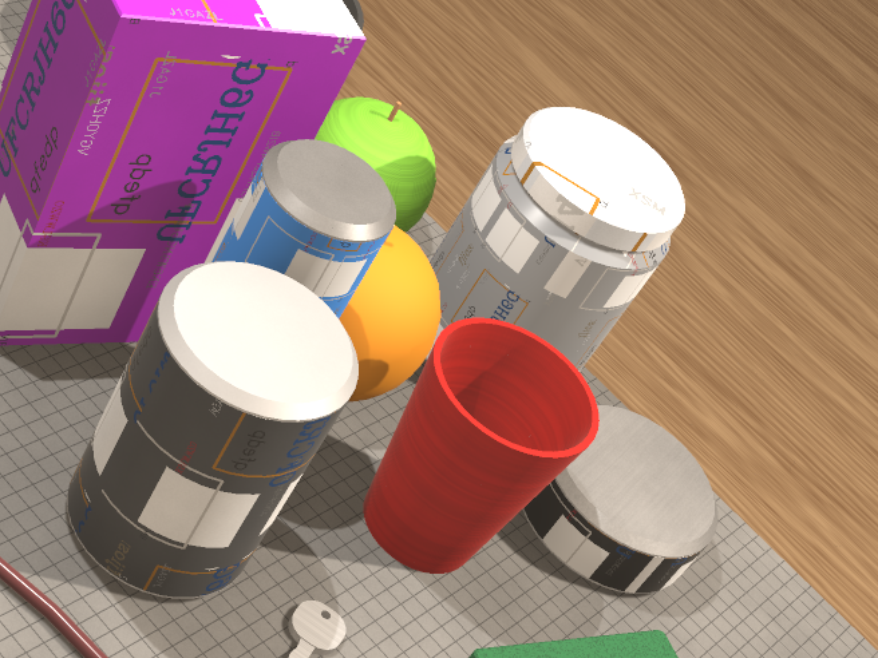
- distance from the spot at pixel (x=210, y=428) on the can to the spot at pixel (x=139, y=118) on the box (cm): 12.5
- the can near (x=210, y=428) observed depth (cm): 56.7
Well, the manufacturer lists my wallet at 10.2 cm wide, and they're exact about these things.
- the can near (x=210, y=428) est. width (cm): 7.1
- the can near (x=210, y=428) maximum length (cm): 12.5
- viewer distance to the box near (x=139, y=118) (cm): 61.6
